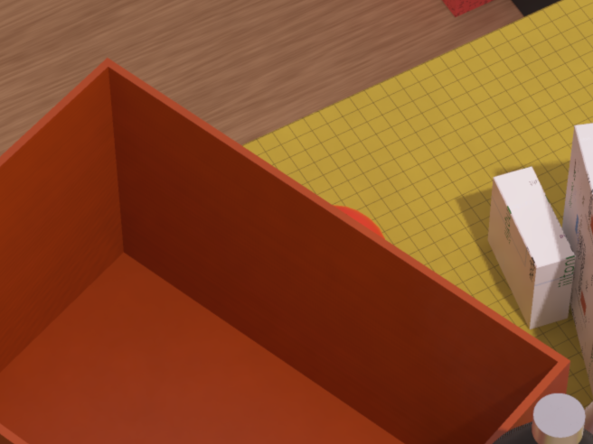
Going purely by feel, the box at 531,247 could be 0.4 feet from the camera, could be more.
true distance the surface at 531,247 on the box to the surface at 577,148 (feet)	0.3
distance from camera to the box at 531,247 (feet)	6.9
